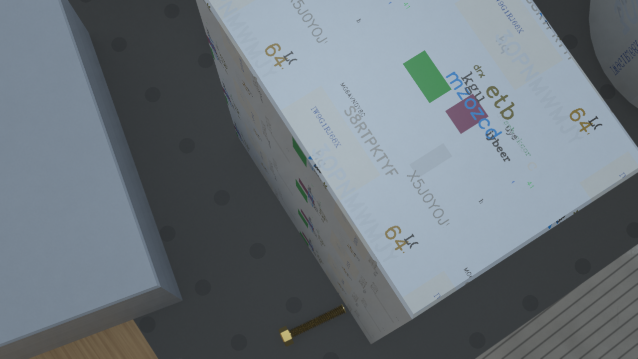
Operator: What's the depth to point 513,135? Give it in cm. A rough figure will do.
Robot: 24 centimetres.
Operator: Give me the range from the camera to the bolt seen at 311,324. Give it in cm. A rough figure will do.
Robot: 39 centimetres.
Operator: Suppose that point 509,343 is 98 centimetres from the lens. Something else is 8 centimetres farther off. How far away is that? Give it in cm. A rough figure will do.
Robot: 106 centimetres.
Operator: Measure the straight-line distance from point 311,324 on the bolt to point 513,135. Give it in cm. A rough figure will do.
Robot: 16 centimetres.
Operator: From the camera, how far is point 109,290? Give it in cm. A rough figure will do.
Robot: 31 centimetres.
